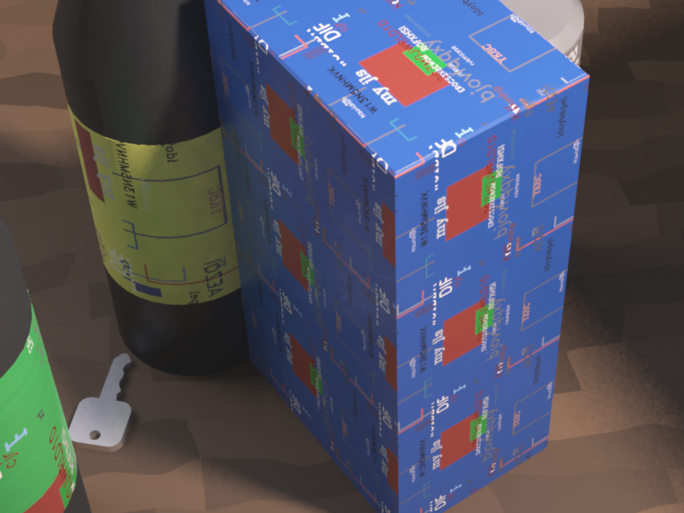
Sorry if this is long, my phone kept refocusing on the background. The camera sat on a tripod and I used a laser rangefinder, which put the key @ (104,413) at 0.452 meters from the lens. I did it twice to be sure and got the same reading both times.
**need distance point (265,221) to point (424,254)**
Approximately 0.068 meters.

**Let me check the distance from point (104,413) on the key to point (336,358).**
Approximately 0.088 meters.

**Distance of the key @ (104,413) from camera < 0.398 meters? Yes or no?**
No.

